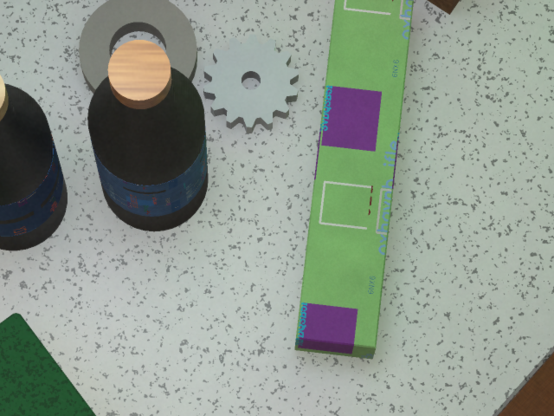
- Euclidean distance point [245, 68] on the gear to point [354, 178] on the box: 0.3 ft
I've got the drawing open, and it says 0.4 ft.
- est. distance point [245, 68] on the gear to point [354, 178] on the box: 0.4 ft
